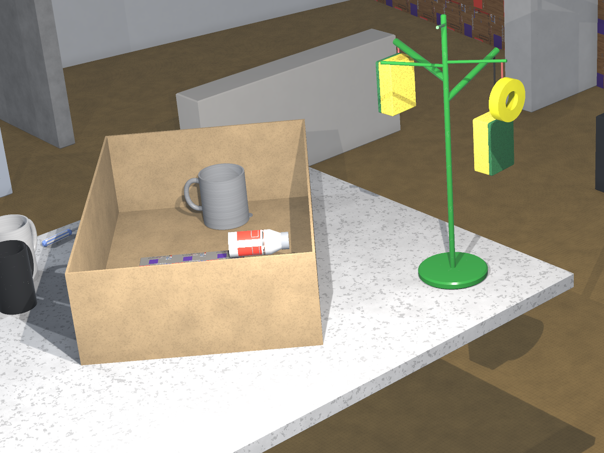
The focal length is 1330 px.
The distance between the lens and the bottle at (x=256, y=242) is 7.4 ft.
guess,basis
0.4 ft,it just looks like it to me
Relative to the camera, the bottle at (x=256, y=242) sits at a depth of 7.4 ft.
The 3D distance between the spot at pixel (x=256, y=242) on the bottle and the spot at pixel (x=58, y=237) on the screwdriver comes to 1.8 ft.
